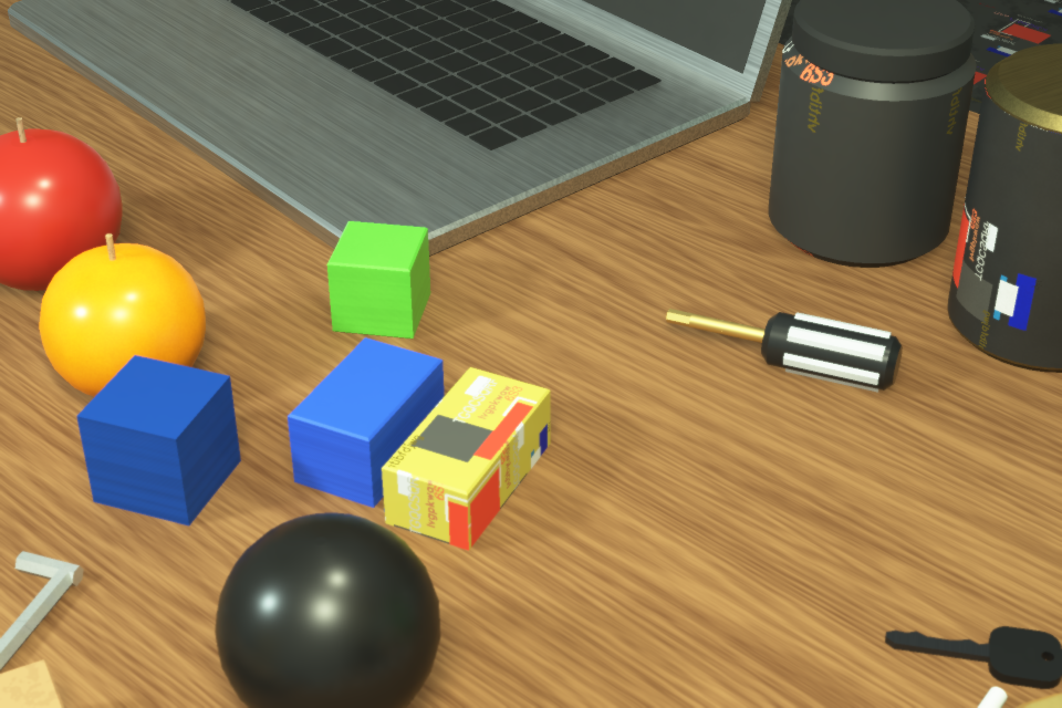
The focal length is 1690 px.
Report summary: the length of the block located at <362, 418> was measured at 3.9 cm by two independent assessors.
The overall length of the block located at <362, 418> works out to 3.9 cm.
